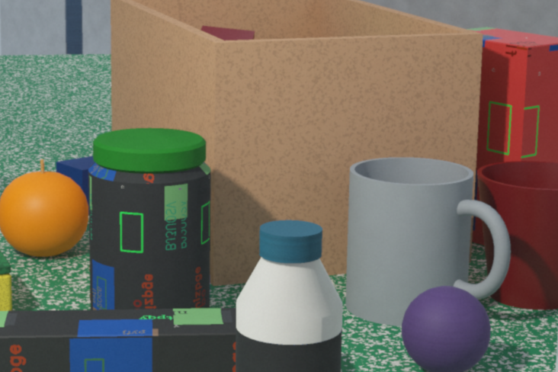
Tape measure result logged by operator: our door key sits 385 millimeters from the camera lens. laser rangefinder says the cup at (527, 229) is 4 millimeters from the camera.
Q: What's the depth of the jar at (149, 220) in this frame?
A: 859 millimeters
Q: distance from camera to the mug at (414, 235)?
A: 889 millimeters
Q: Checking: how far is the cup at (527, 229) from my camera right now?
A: I think there's been a mix-up: it looks like 922 millimeters, not 4 millimeters.
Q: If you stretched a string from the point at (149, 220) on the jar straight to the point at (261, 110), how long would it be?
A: 142 millimeters
